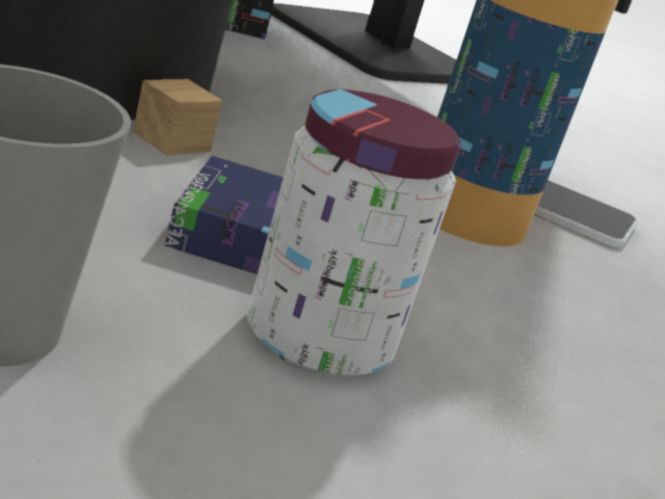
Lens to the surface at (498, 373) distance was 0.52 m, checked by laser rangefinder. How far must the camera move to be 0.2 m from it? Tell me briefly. Going by the figure you gave, it's 0.32 m.
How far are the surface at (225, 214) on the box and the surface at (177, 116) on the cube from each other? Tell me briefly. I get 0.139 m.
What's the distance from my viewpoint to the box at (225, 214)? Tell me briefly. Depth: 0.54 m.
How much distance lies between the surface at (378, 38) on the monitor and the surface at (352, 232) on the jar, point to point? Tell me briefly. Straight line: 0.711 m.
